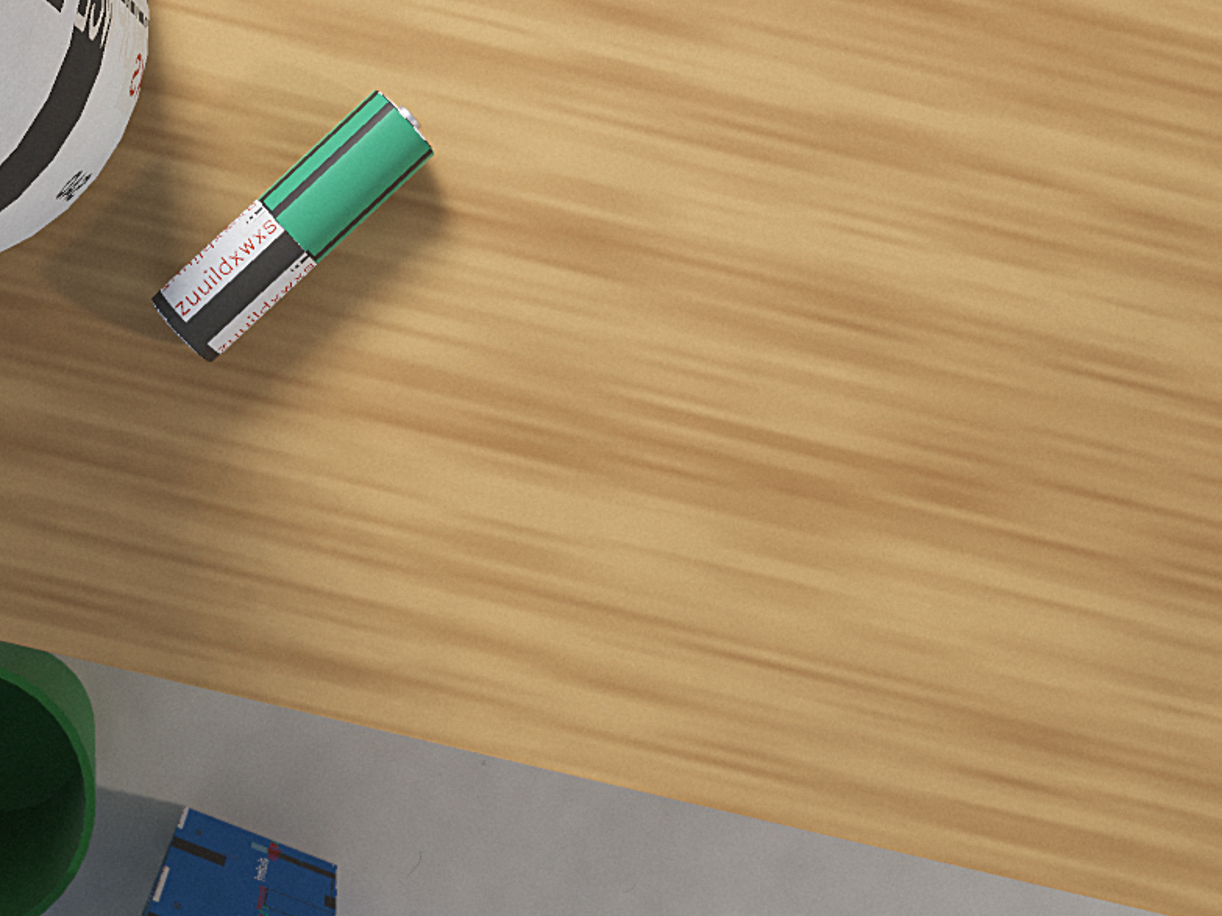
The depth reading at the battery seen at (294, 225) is 27.8 cm.
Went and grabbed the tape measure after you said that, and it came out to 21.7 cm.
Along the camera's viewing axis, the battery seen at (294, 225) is 21.7 cm out.
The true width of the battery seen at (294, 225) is 1.1 cm.
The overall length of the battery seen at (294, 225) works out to 3.9 cm.
